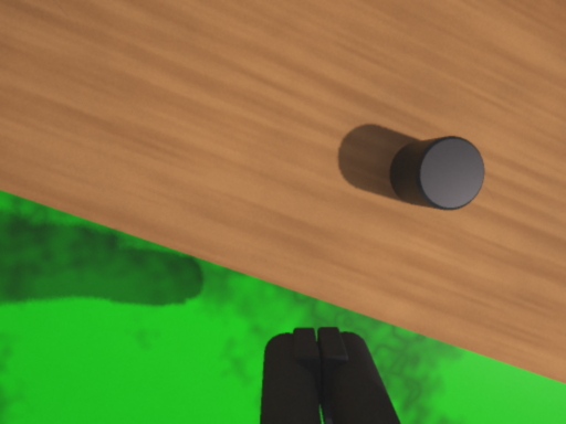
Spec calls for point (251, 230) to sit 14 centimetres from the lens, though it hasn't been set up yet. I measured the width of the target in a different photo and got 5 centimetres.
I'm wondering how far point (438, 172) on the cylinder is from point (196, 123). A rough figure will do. 9 centimetres
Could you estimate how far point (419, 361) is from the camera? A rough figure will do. 17 centimetres
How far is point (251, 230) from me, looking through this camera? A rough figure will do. 15 centimetres
